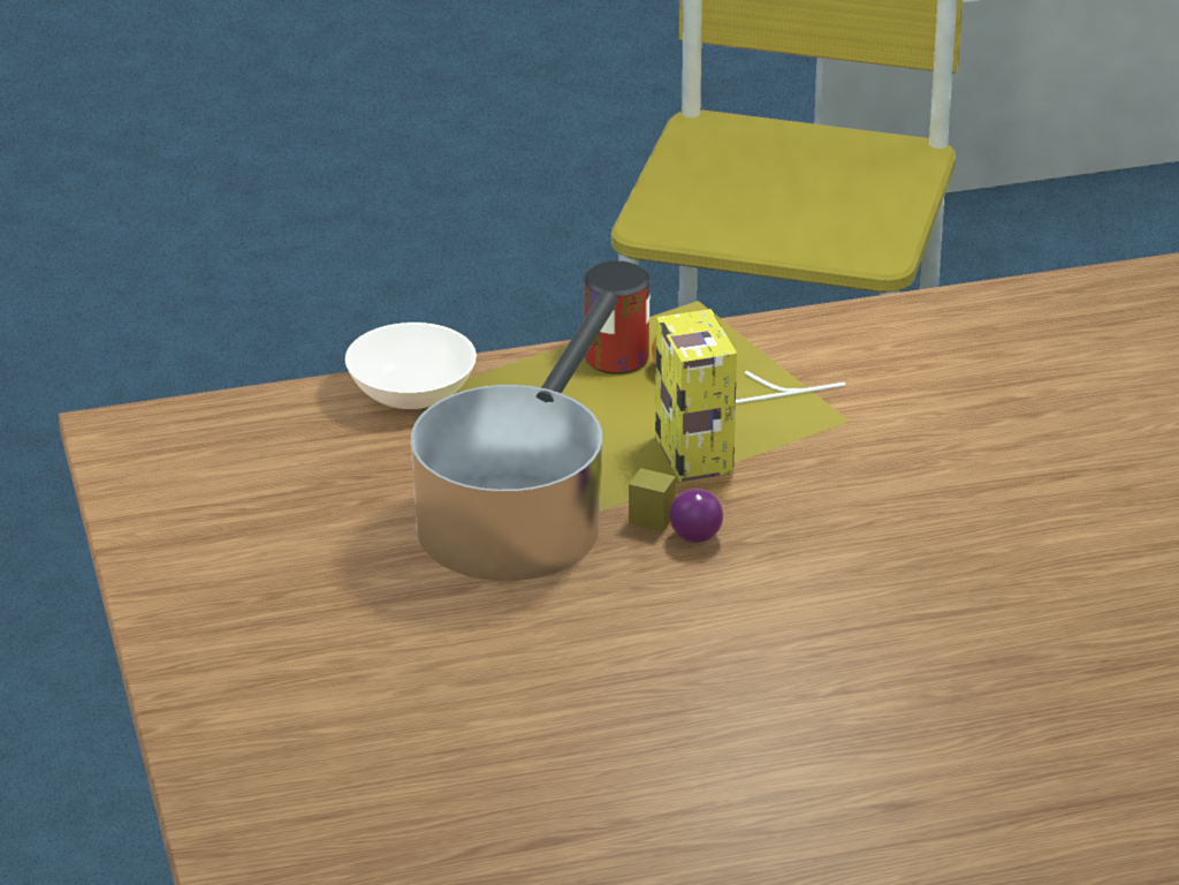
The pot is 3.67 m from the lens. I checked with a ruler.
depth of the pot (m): 3.67
